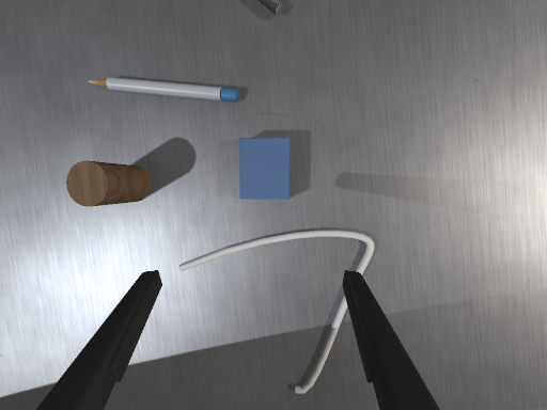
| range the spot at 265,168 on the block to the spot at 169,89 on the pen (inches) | 3.8 |
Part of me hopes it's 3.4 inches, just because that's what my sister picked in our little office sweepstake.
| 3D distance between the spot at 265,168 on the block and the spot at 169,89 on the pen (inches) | 3.8 |
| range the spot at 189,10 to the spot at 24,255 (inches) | 10 |
